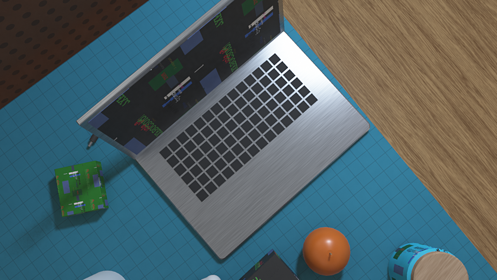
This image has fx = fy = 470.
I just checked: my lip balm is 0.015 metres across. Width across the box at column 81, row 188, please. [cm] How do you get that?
Distance from the camera: about 78.1 cm
Edge pixels: (58, 192), (104, 184)
Apparent size = sqrt((104 - 58)^2 + (192 - 184)^2) = 47 px
Actual size = distance from the camera * apparent size / focal length = 78.1 * 47 / 470 = 7.8 cm
